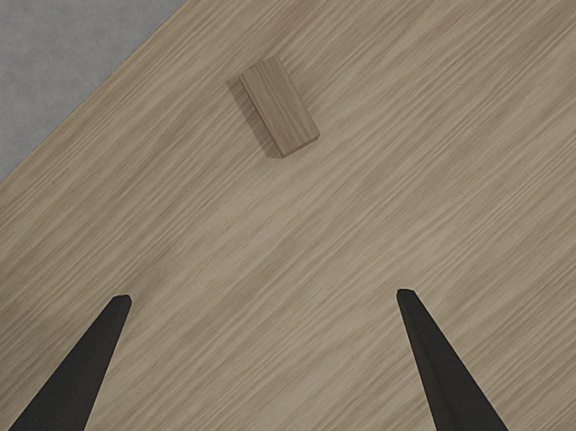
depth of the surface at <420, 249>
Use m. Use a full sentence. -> Measured from the camera, the surface at <420, 249> is 0.372 m away.
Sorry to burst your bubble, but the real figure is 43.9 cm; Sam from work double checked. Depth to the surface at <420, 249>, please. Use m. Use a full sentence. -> The depth of the surface at <420, 249> is 0.439 m.
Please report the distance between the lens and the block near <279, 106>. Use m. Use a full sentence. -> The block near <279, 106> sits 0.396 m from the camera.
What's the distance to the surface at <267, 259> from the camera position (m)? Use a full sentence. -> Along the camera's viewing axis, the surface at <267, 259> is 0.437 m out.
